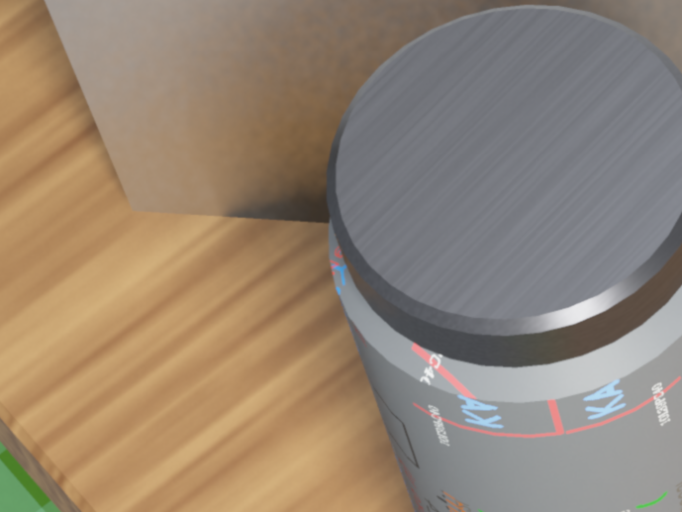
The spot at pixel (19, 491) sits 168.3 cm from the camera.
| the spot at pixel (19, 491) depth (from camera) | 168.3 cm |
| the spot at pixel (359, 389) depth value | 80.3 cm |
